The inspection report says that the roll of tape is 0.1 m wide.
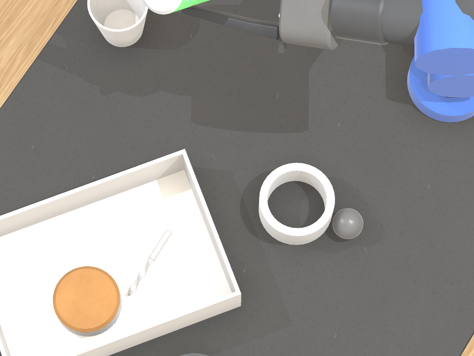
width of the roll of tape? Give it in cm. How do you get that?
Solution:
Actual span = 10.0 cm (as stated)
No estimate is needed, so the answer is 10.0 cm.
